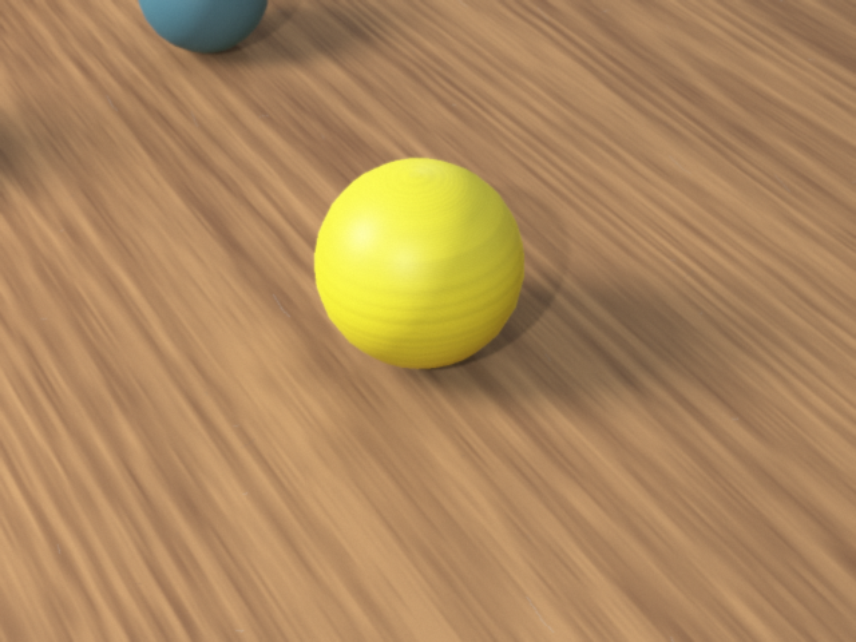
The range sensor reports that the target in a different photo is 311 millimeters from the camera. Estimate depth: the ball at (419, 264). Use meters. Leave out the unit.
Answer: 0.495
